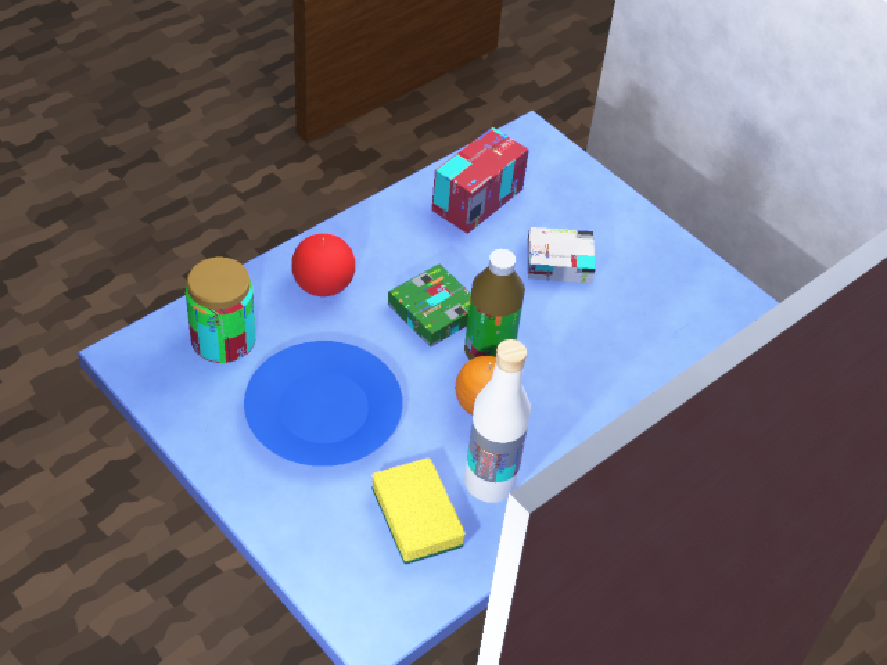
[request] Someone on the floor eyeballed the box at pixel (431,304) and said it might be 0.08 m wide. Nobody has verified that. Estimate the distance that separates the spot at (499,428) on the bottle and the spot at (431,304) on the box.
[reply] 0.3 m
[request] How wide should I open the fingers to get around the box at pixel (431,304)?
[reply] 0.09 m
